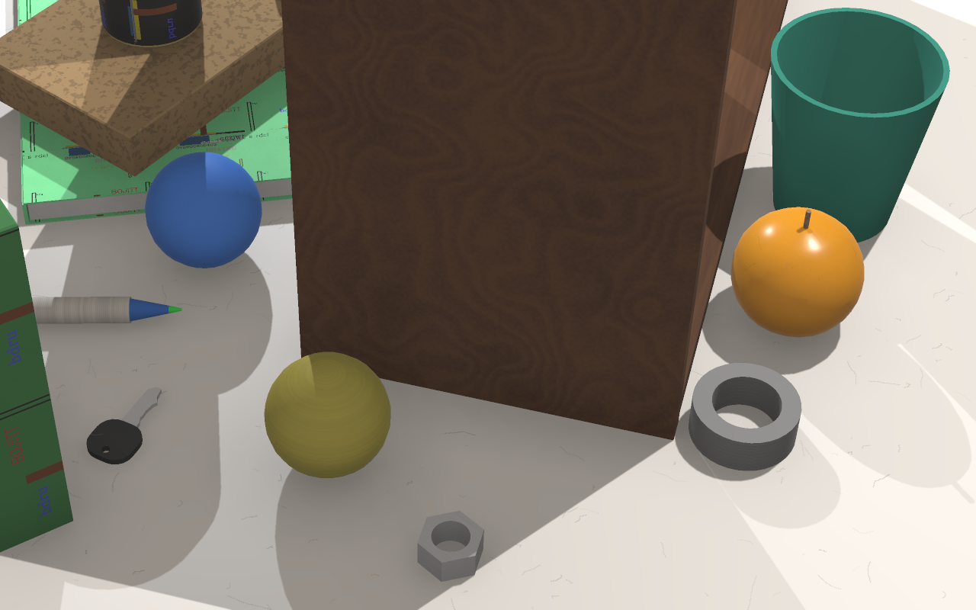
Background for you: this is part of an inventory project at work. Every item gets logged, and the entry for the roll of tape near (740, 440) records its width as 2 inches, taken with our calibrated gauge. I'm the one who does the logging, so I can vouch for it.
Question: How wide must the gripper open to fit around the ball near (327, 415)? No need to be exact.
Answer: ~2 inches

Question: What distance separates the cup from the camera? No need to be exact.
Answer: ~39 inches

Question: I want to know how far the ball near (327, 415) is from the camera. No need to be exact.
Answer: ~35 inches

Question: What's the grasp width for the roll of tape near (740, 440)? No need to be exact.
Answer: 2 inches

